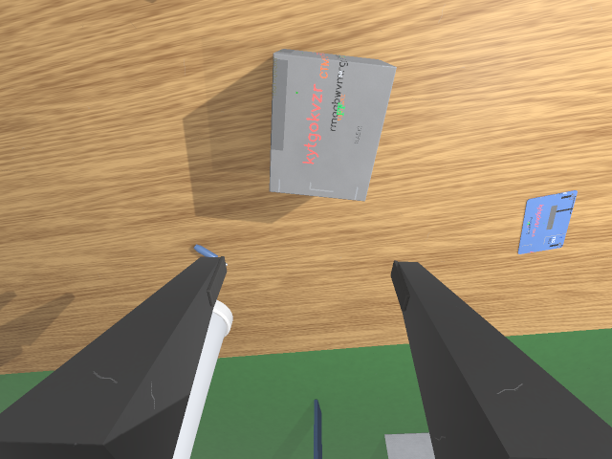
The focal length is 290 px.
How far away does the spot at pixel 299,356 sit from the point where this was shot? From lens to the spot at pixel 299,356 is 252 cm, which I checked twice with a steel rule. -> 252 cm
